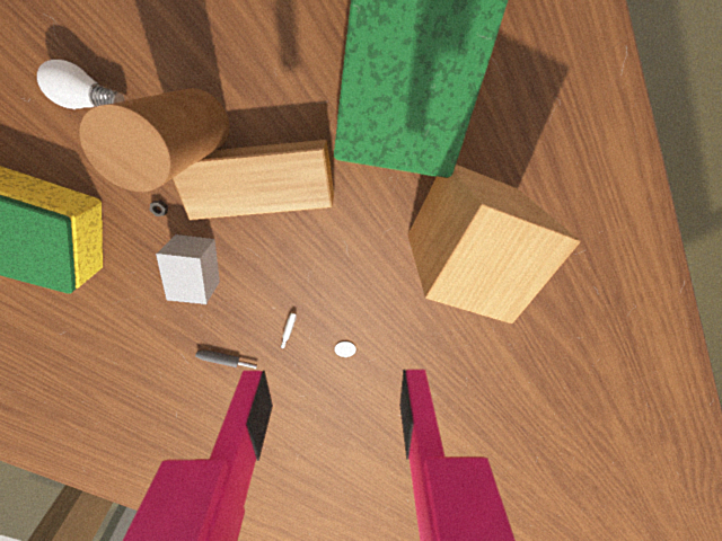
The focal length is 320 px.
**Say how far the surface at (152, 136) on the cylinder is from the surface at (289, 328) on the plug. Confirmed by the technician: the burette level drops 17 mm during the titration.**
186 mm.

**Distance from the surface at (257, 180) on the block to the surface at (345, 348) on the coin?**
175 mm.

